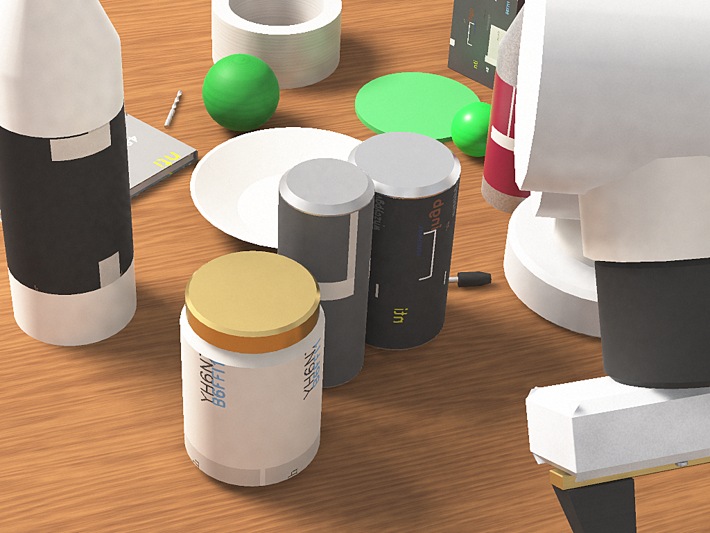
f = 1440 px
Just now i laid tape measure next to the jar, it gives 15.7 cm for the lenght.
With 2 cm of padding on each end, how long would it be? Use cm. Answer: That would be 19.7 cm.
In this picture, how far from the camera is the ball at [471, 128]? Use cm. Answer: It's 126.9 cm away.
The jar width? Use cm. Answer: 9.1 cm
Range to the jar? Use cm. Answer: It's 89.6 cm away.
